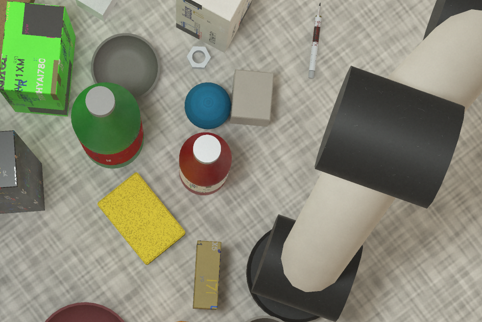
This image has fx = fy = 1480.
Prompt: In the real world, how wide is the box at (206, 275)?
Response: 0.03 metres

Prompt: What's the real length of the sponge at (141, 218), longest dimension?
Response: 0.1 metres

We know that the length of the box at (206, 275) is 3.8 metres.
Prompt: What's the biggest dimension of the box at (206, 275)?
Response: It looks closer to 0.08 metres, so I'd double-check that 3.8 metres.

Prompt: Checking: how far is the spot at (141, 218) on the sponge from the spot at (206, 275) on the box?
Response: 0.12 metres

